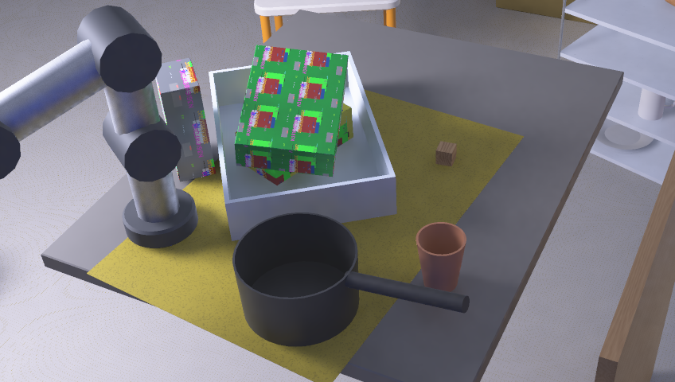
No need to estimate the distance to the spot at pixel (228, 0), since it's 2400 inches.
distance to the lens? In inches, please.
About 147.5 inches, going by the photo. Is 2400 inches a typo?

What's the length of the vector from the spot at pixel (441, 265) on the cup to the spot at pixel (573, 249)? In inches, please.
53.1 inches

